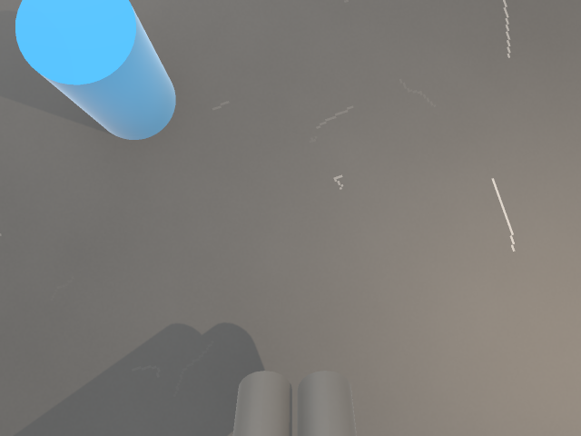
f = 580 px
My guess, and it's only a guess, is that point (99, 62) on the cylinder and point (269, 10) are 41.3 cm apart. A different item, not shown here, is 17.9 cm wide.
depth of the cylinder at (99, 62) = 10.6 cm.
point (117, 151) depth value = 15.2 cm.
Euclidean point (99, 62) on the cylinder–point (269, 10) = 6.5 cm.
